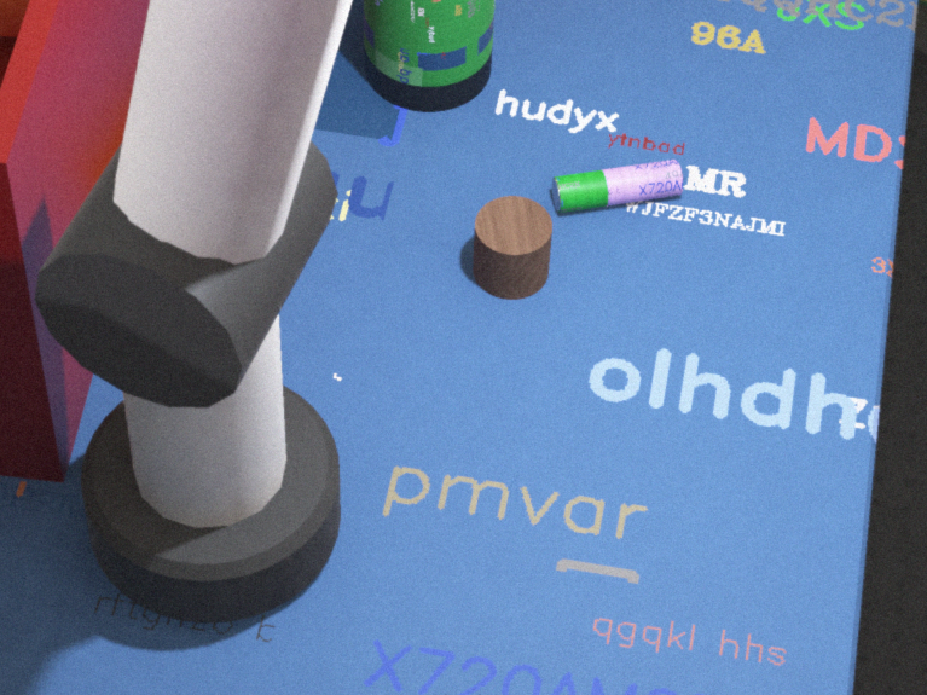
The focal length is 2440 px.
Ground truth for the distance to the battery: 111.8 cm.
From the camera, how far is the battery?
111.8 cm.
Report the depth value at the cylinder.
About 107.1 cm.
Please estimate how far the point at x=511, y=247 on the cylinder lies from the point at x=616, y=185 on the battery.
About 7.4 cm.
